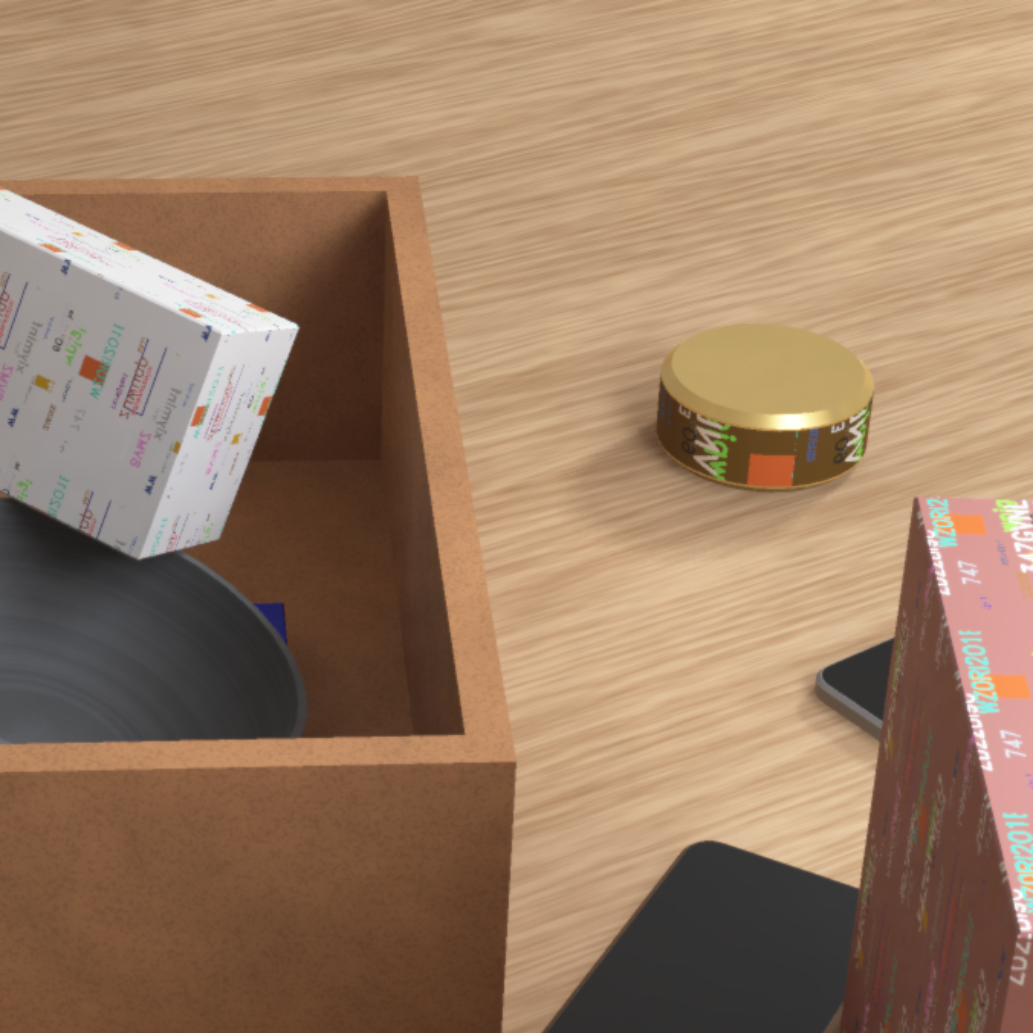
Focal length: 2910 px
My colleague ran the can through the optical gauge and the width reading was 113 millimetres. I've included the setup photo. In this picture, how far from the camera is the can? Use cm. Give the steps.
True size ≈ 11.3 cm (as stated)
Endpoints: (657, 408), (871, 408)
Apparent size = 871 − 657 = 214 px
Depth = focal length × true size / apparent size = 2910 × 11.3 / 214 = 153.7 cm
